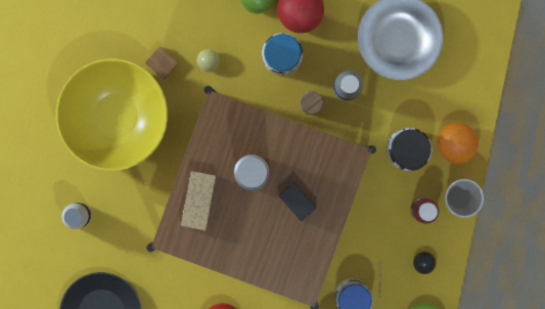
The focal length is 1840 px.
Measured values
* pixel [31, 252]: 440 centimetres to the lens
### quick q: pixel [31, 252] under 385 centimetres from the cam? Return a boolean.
false

